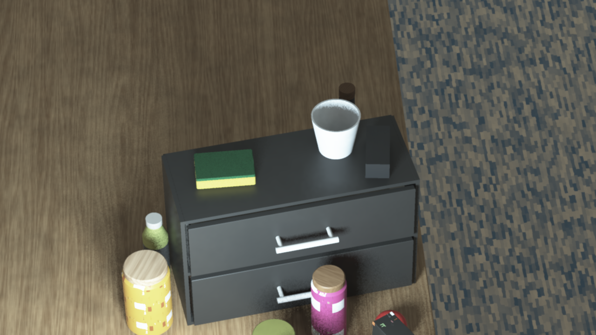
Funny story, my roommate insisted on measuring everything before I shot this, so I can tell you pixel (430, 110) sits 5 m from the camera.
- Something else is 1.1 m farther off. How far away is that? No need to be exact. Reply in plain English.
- That comes to 6.1 m.
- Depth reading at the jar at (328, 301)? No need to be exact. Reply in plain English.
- Depth: 3.3 m.
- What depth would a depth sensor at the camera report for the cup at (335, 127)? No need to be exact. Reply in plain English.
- Depth: 3.4 m.
